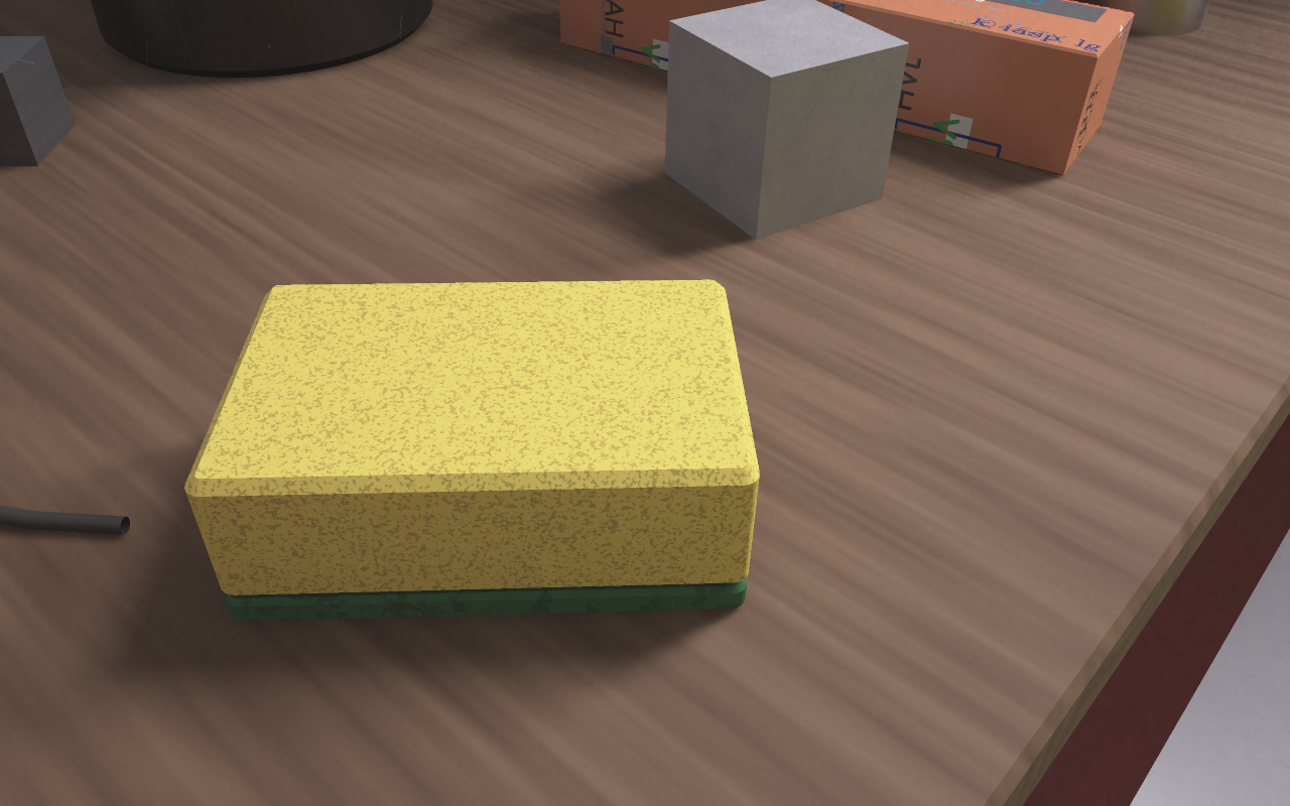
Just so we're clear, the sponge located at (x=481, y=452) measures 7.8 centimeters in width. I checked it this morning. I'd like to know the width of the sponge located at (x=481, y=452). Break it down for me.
Physical size: about 7.8 cm, as given
Answer: 7.8 cm
